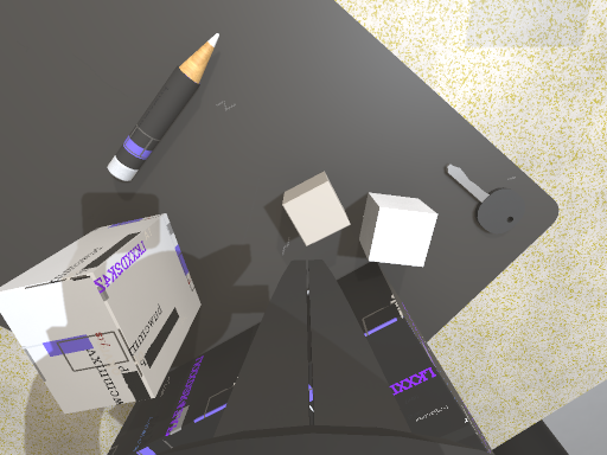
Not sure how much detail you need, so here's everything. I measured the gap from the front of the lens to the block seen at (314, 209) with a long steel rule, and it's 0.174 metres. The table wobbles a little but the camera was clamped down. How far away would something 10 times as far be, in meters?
1.74 metres.
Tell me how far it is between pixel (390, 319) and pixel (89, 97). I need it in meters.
0.197 metres.
